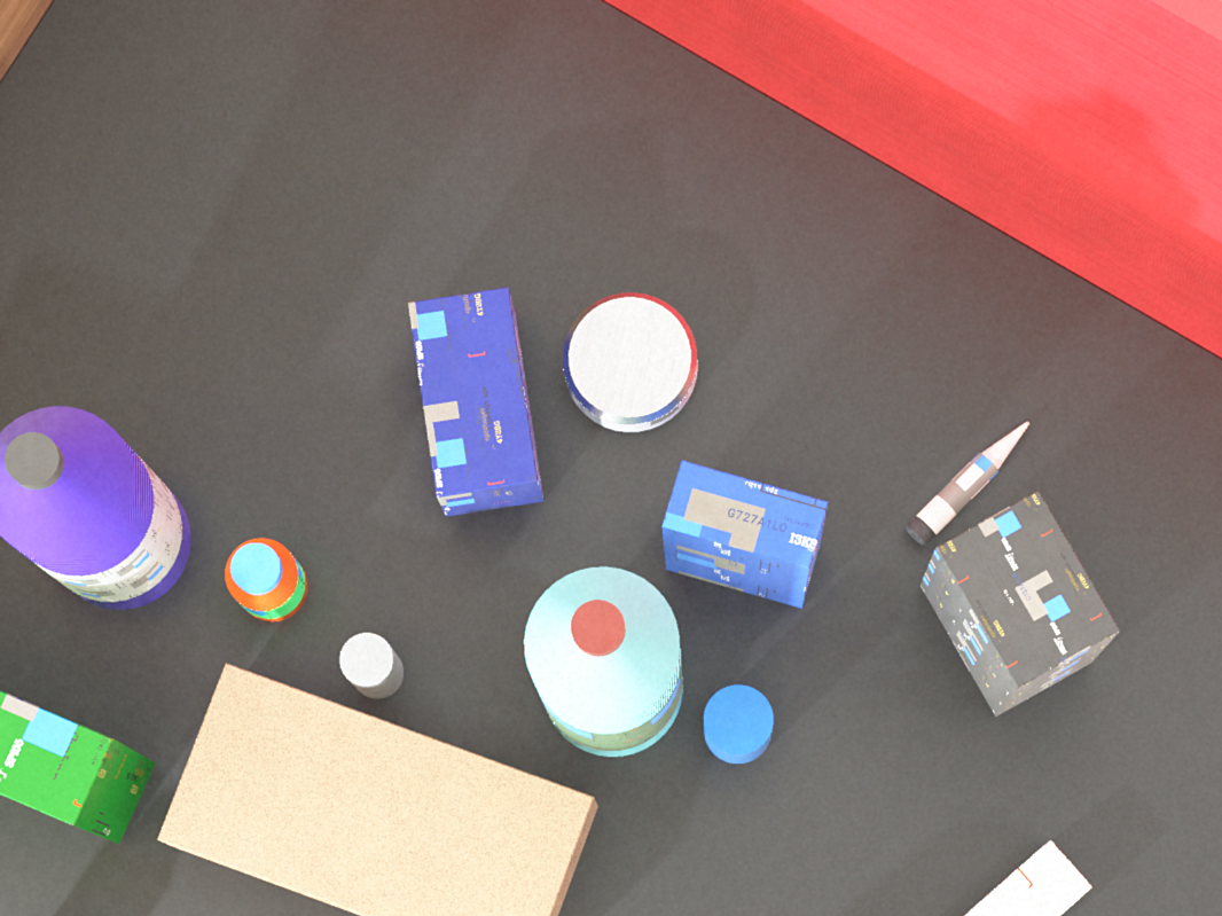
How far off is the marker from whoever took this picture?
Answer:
7.6 feet.
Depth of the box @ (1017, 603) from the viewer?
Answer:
7.1 feet.
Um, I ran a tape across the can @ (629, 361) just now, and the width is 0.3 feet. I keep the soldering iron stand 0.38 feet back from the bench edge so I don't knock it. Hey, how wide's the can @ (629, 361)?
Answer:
0.3 feet.
